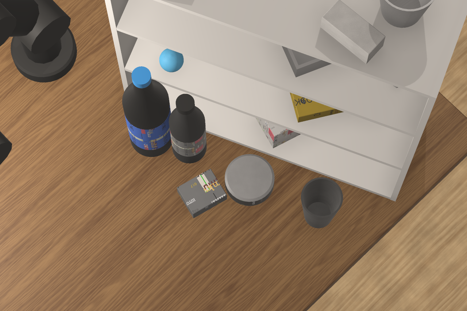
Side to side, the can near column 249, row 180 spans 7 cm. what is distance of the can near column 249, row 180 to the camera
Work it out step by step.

Actual size ≈ 7.0 cm (from the question)
Edges: (224, 180), (274, 180)
Apparent size = 274 - 224 = 50 px
Focal length ≈ 1440 px
Depth = focal length × actual size / apparent size = 1440 × 7.0 / 50 = 201.6 cm
